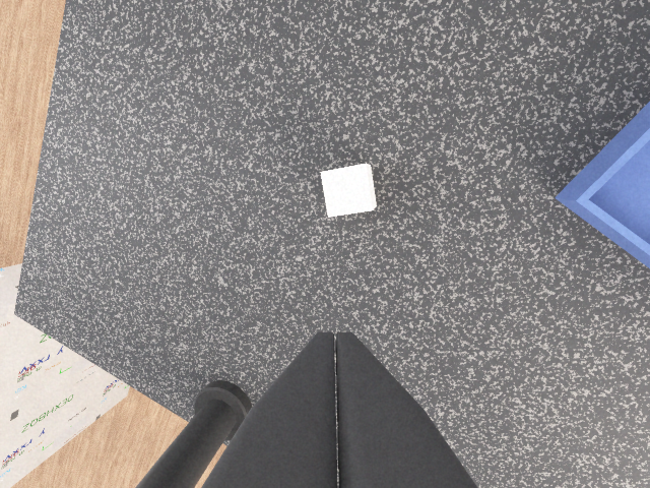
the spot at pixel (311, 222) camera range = 16 inches
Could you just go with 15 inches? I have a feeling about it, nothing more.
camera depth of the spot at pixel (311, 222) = 16 inches
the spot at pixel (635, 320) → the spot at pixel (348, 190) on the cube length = 13 inches
